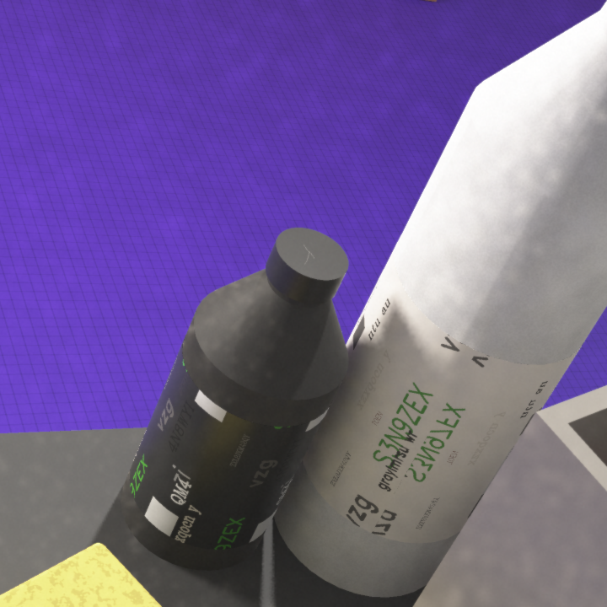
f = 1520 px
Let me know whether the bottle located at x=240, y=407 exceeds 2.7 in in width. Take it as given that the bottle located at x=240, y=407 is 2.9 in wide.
yes
